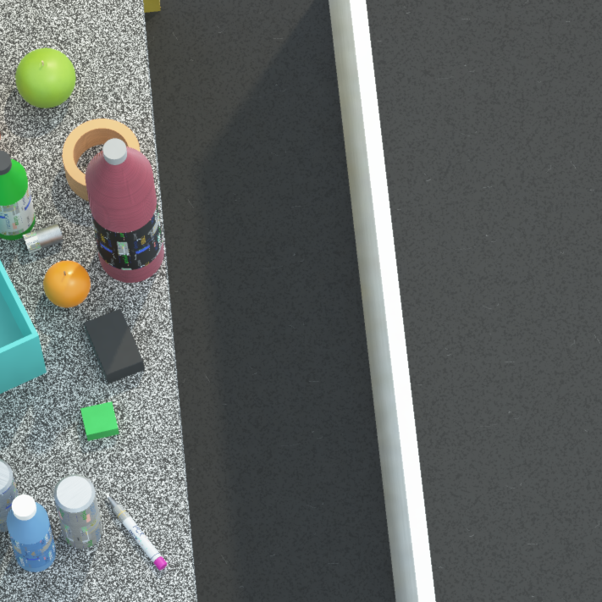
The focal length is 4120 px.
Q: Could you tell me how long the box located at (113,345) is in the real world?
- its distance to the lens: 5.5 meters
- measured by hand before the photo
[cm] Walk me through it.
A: Distance from the camera = 550.0 cm (your figure)
Edge pixels: (101, 316), (126, 376)
Size in pixels = sqrt((126 - 101)^2 + (376 - 316)^2) = 65 px
True size = distance from the camera * size in pixels / focal length = 550.0 * 65 / 4120 = 8.7 cm
